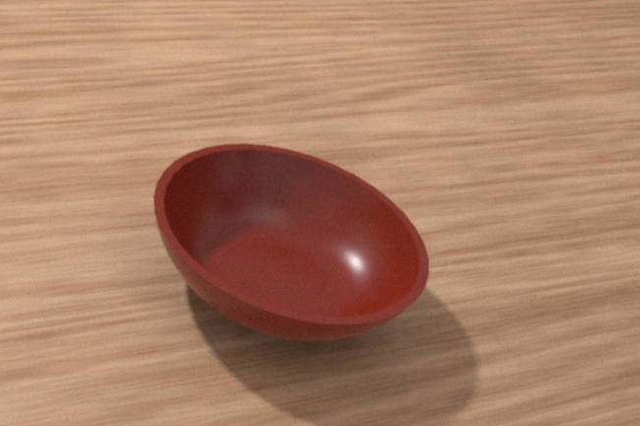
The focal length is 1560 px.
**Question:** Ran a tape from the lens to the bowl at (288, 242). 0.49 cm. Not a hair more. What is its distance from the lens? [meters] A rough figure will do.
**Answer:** Roughly 0.49 meters. The 0.49 cm figure must have the wrong number or unit.

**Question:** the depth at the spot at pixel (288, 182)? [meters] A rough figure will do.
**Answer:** 0.49 meters

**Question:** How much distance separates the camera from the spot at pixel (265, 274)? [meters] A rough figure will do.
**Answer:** 0.47 meters

